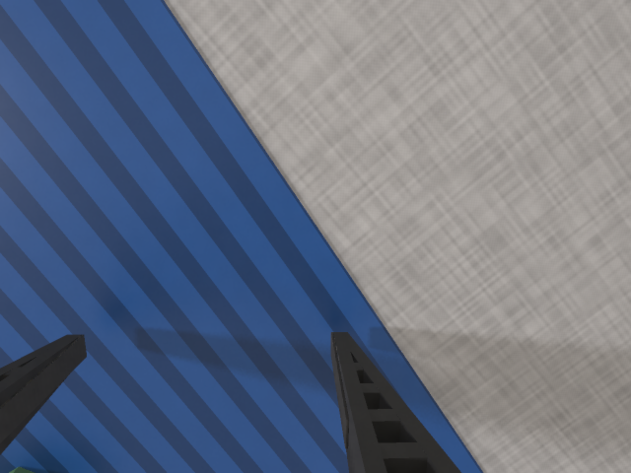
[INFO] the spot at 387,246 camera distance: 11.2 cm
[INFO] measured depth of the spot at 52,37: 9.8 cm
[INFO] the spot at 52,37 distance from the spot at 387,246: 10.3 cm
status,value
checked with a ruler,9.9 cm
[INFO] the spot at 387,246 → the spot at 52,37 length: 9.9 cm
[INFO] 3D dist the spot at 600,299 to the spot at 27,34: 16.7 cm
